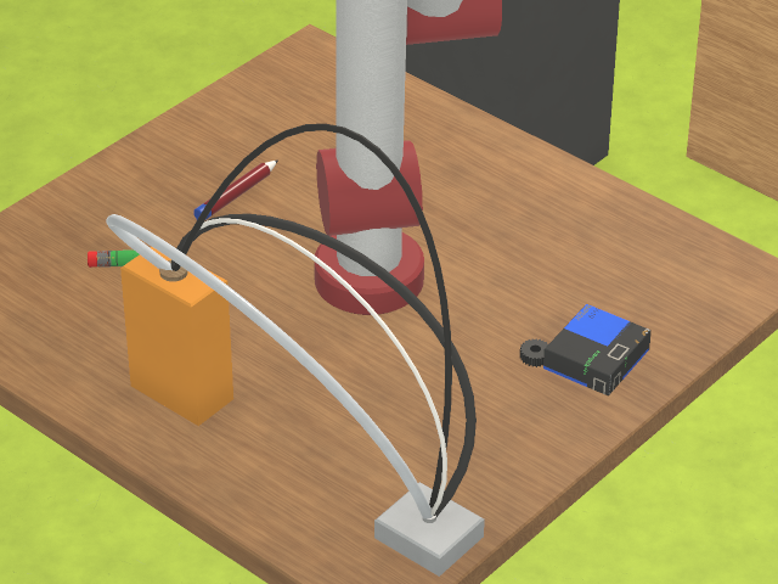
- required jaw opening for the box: 8 cm
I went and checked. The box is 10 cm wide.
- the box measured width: 10 cm
